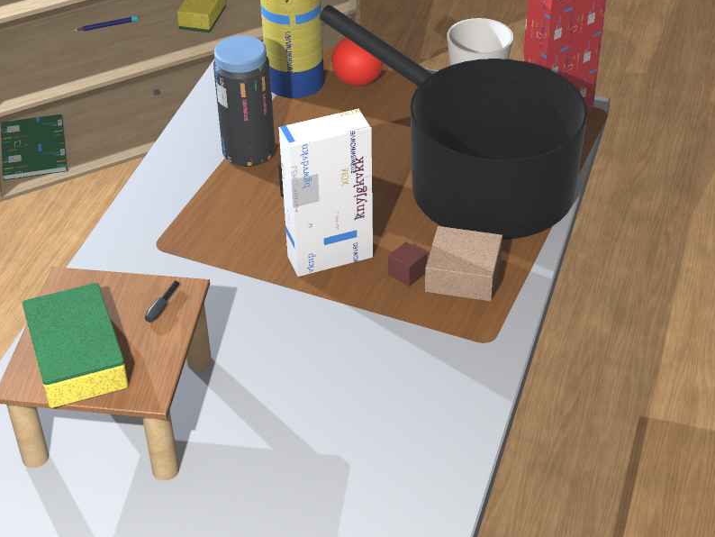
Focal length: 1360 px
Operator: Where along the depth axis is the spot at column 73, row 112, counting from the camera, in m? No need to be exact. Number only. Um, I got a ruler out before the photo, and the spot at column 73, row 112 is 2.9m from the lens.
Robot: 2.9
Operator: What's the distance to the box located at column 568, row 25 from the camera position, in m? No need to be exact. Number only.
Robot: 1.7
